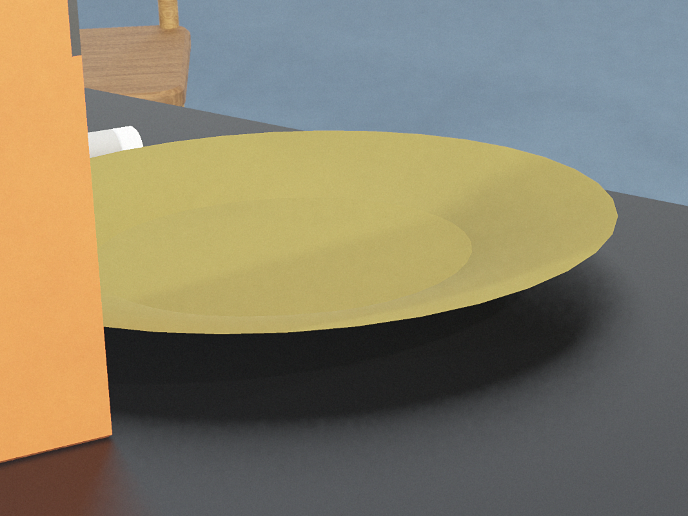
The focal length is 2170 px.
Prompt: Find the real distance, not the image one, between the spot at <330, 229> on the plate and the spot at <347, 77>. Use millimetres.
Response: 4054 millimeters.

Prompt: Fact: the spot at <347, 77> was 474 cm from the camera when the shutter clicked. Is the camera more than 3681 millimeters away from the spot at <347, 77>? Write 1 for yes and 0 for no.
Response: 1

